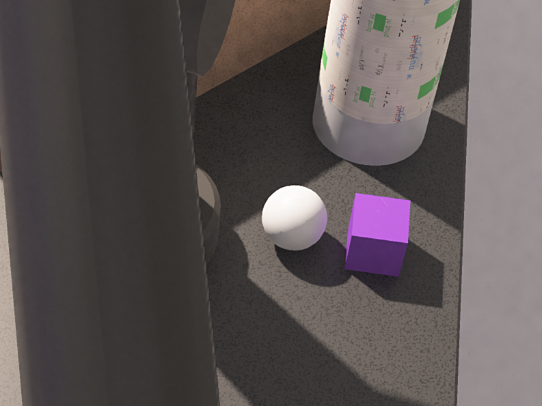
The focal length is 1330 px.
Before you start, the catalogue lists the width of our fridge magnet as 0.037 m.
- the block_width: 0.036 m
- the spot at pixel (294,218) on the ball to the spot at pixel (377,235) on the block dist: 0.05 m
